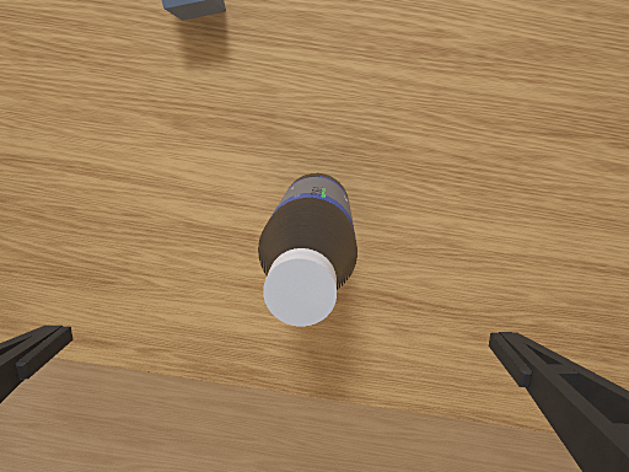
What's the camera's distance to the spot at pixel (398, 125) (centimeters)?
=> around 29.8 centimetres
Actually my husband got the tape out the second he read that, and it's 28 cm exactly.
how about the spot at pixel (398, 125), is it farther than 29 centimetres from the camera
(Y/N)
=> N
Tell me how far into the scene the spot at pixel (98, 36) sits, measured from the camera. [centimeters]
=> around 27.2 centimetres
